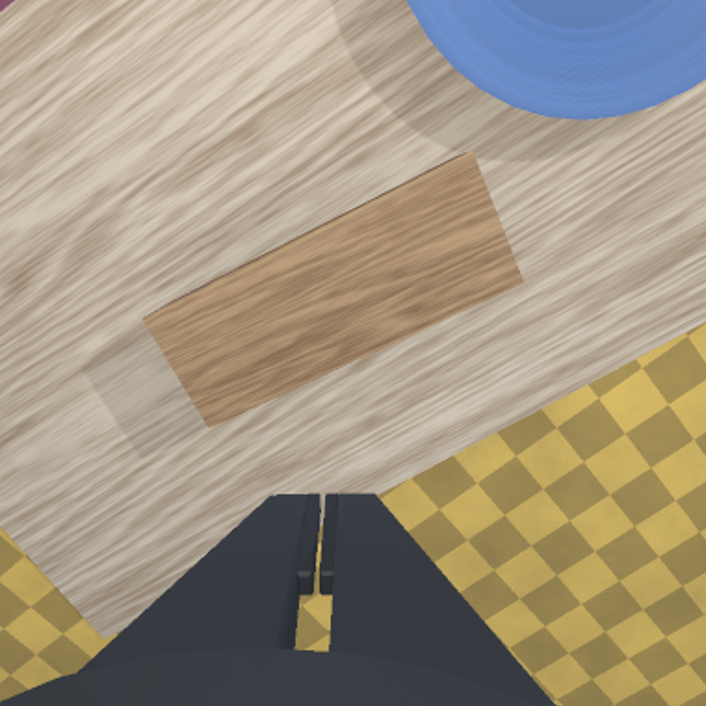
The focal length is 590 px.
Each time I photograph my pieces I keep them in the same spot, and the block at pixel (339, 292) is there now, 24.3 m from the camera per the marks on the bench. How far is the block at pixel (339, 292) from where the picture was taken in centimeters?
That 24.3 m doesn't fit this picture. I'd estimate 24.3 cm.

